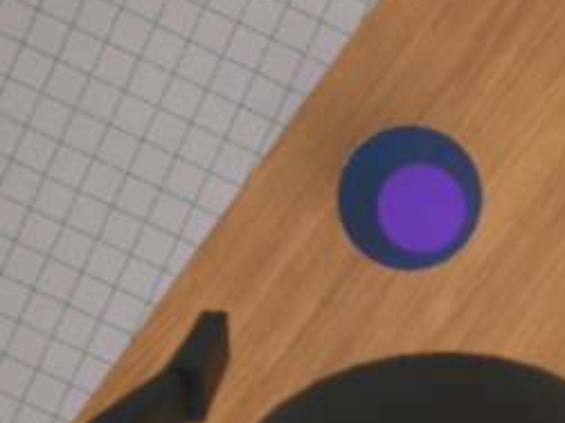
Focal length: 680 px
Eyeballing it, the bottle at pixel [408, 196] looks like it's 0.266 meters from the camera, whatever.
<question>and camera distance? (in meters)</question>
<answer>Approximately 0.23 meters.</answer>
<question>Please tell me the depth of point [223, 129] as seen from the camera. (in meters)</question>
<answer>Approximately 0.386 meters.</answer>
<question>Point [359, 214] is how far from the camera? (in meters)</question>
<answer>Approximately 0.264 meters.</answer>
